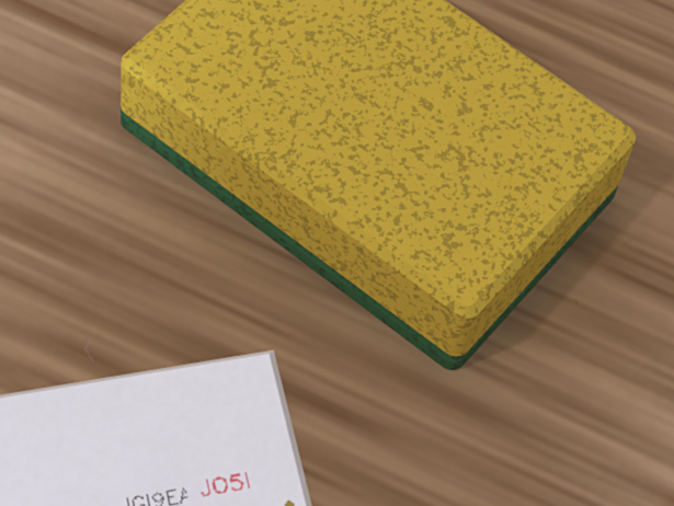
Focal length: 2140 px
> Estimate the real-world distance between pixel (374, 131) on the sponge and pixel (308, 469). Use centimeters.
8 centimeters.
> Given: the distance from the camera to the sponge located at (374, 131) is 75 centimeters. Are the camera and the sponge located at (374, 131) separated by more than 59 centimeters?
Yes.
